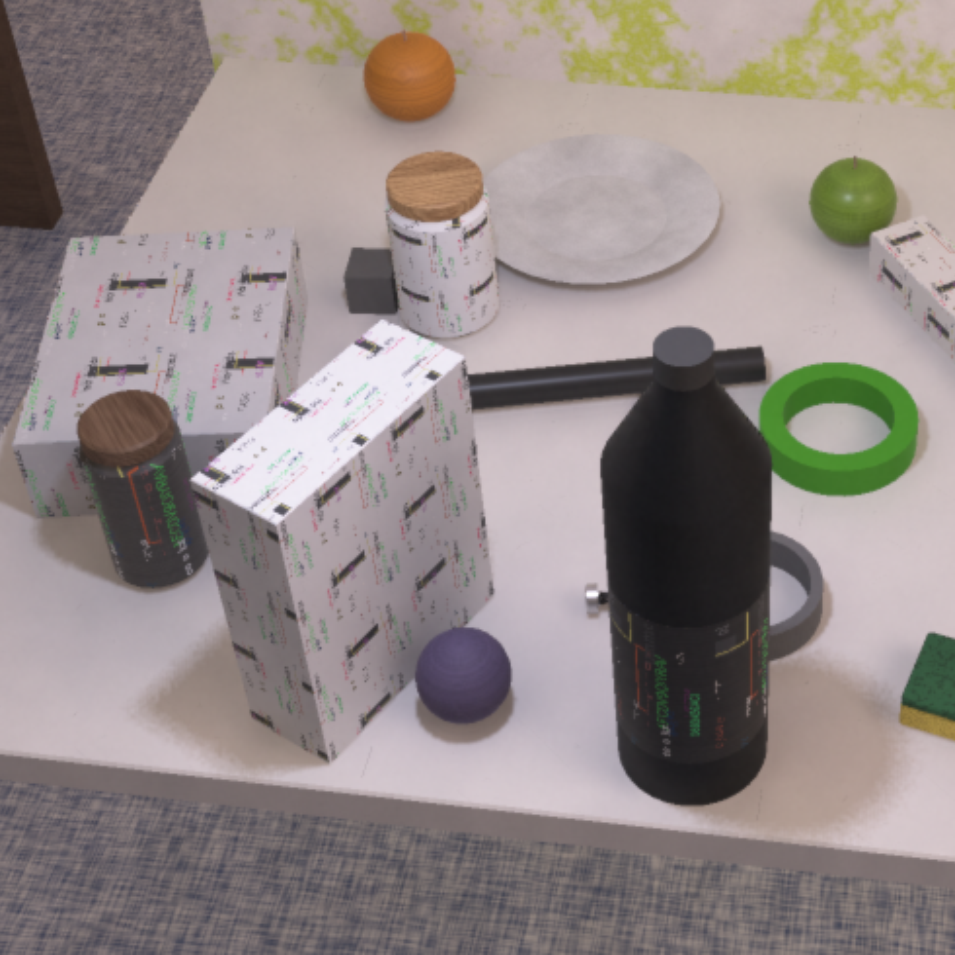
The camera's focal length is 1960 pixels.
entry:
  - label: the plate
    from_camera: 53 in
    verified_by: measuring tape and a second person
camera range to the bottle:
34 in
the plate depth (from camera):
53 in
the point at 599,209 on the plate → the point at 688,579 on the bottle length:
21 in
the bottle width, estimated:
3 in
